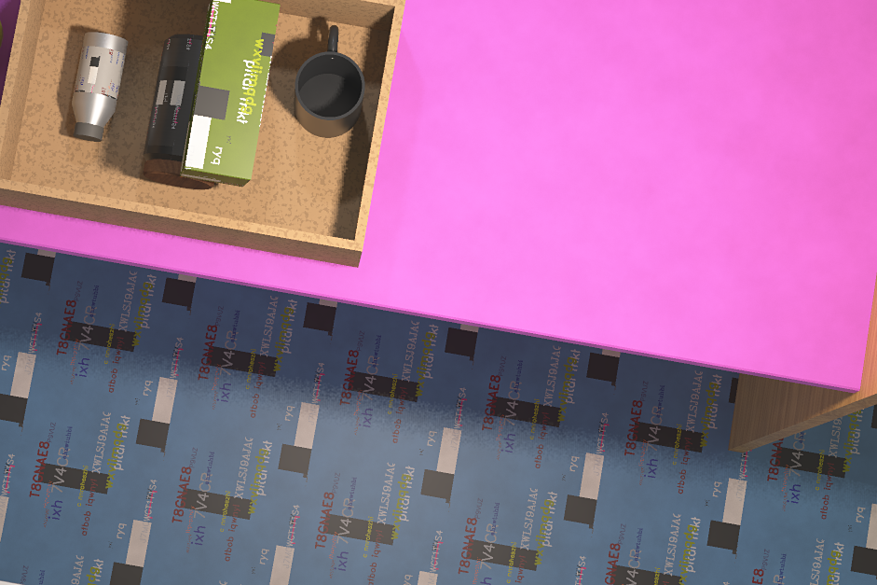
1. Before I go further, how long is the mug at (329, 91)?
~0.4 ft
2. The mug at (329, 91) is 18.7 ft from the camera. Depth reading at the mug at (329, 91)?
18.7 ft
